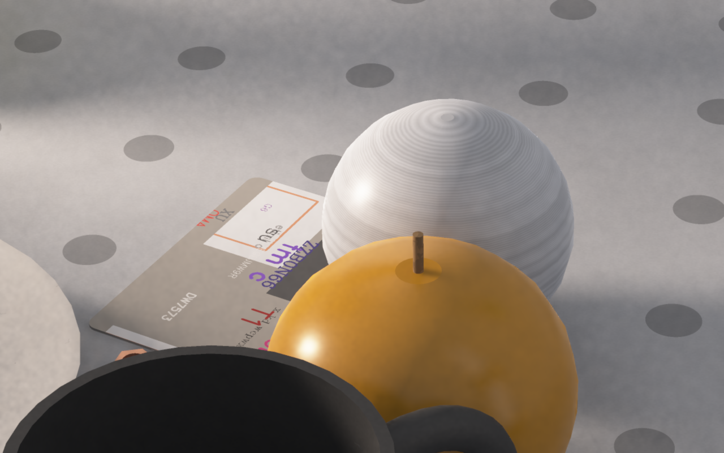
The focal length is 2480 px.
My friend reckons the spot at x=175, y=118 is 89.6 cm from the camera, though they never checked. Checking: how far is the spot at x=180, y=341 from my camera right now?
66.9 cm
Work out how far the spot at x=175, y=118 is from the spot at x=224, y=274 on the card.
8.8 cm
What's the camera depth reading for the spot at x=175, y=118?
76.7 cm
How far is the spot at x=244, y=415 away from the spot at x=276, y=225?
17.4 cm
